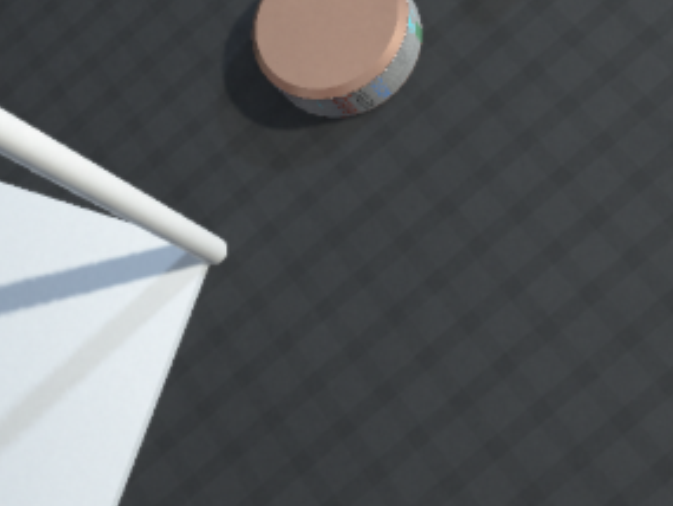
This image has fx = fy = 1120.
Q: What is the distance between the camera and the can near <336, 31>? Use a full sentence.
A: The z-distance from the camera to the can near <336, 31> is 0.557 metres.
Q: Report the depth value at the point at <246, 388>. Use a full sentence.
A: The z-distance from the camera to the point at <246, 388> is 0.566 metres.
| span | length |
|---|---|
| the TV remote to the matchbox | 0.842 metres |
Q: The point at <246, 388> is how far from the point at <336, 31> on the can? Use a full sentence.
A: Taking depth into account, the point at <336, 31> on the can and the point at <246, 388> are 0.184 metres apart.
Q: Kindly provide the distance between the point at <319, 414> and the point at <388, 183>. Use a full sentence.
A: A string stretched from the point at <319, 414> to the point at <388, 183> would measure 0.119 metres.
